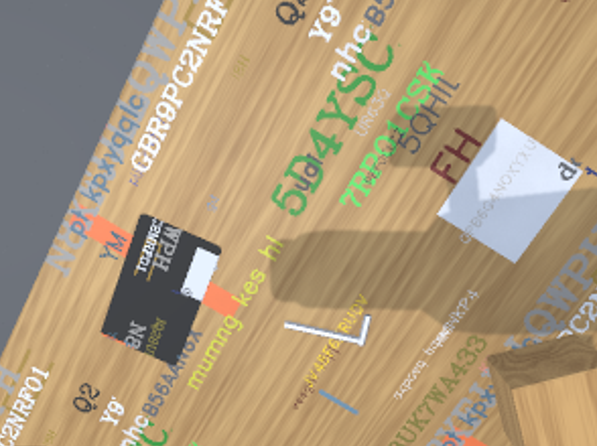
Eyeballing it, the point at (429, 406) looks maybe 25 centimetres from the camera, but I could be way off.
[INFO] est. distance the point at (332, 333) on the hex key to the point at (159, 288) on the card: 11 centimetres
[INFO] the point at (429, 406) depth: 33 centimetres
